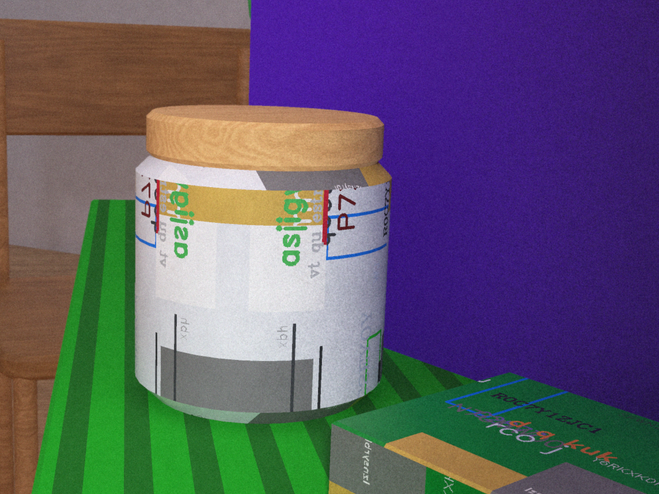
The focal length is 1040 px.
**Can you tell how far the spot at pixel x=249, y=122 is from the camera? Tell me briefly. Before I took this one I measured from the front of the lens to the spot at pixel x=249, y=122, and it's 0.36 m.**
The z-distance from the camera to the spot at pixel x=249, y=122 is 0.36 m.

